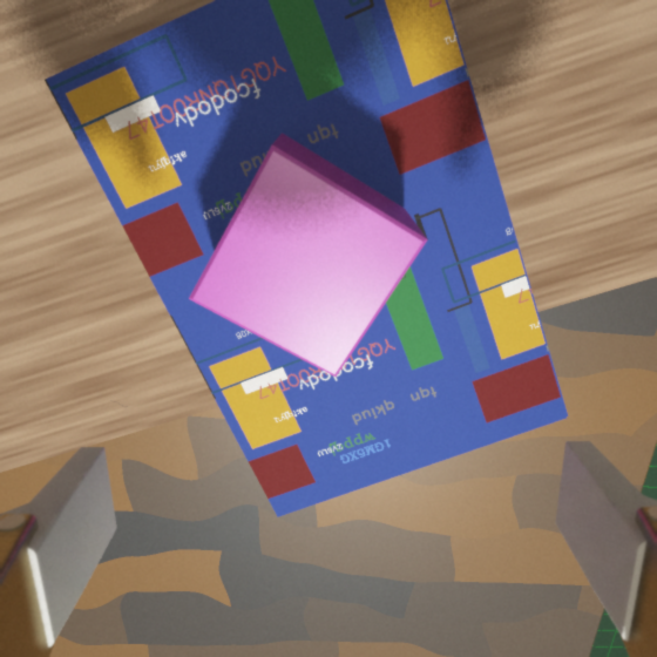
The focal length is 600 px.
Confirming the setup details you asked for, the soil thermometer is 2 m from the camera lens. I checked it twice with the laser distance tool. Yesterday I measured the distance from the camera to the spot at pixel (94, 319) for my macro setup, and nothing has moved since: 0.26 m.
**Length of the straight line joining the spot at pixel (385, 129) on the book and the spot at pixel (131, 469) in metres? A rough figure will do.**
0.19 m

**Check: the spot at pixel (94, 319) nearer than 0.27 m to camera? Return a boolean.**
true

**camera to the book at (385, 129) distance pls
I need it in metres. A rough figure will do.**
0.22 m

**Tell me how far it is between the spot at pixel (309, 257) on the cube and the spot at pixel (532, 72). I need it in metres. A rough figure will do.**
0.12 m

